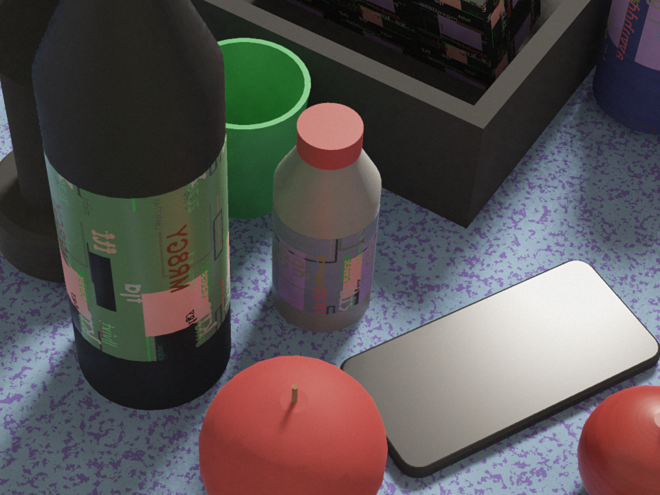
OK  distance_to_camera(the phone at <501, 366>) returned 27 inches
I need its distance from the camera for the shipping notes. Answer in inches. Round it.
27 inches
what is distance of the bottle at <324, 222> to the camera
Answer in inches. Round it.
25 inches
